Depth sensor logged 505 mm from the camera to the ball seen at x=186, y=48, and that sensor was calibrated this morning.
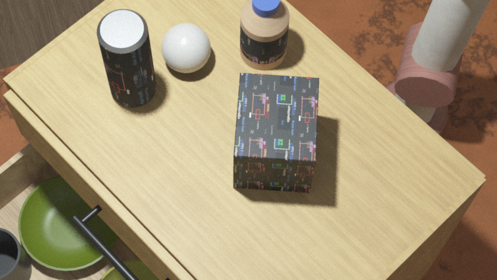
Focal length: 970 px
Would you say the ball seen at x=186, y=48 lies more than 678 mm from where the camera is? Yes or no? no
